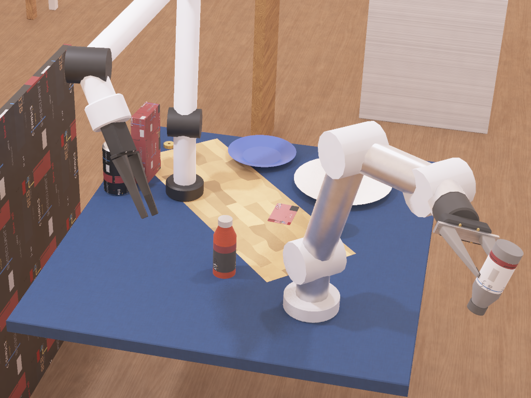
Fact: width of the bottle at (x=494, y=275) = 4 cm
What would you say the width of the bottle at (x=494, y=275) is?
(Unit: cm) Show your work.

Physical size = 4.0 cm, as given
Answer: 4.0 cm
